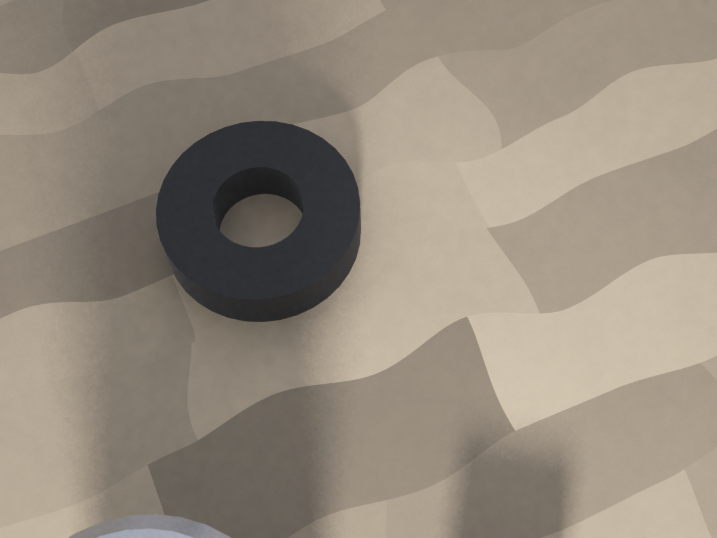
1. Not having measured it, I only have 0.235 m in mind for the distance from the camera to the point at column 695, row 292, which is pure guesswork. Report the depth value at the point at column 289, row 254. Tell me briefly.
The distance from the camera to the point at column 289, row 254 is 0.375 m.
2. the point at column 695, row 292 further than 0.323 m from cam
Yes
